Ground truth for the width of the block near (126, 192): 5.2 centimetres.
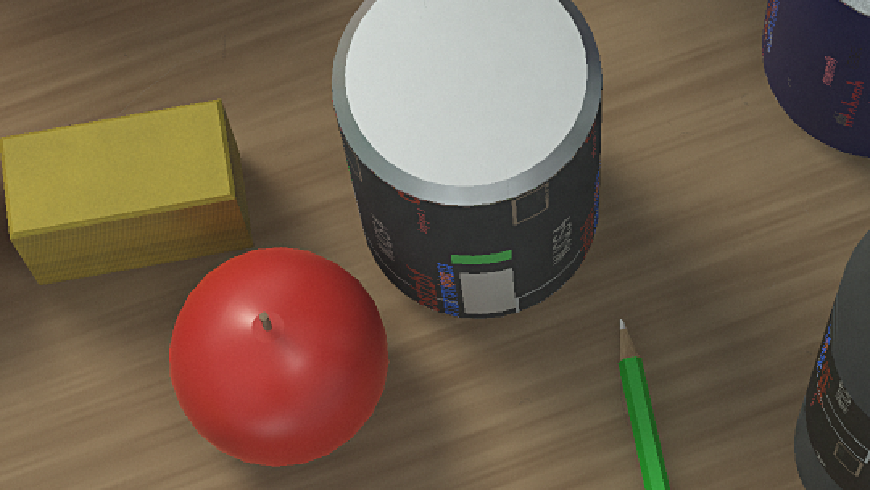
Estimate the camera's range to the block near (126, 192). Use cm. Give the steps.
Actual size ≈ 5.2 cm, as given
Opposite edges: (7, 213), (242, 172)
Size in the image = √((242 − 7)² + (213 − 172)²) = 239 px
Focal length ≈ 2500 px
Distance from the camera = focal length × actual size ÷ size in the image = 2500 × 5.2 ÷ 239 = 54.4 cm
